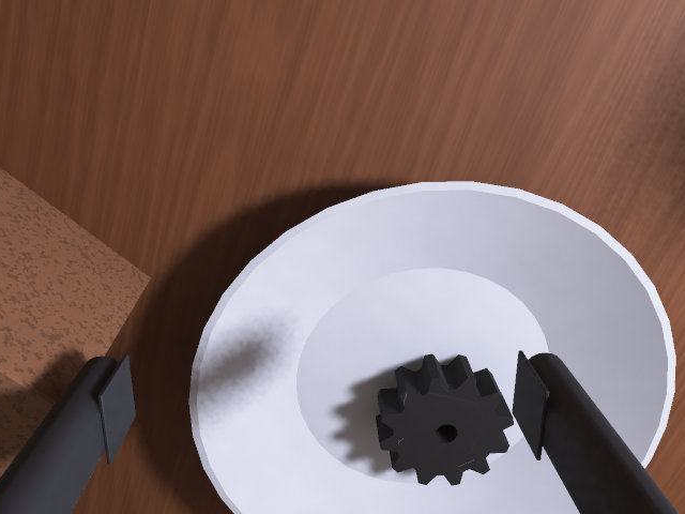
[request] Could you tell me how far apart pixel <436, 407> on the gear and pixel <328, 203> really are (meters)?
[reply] approx. 0.092 m
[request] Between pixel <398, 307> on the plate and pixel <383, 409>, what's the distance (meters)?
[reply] approx. 0.042 m
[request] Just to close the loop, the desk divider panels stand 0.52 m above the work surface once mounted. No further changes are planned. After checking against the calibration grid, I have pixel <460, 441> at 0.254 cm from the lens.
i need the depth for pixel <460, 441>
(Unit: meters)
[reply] I think there's been a mix-up: it looks like 0.254 m, not 0.254 cm.
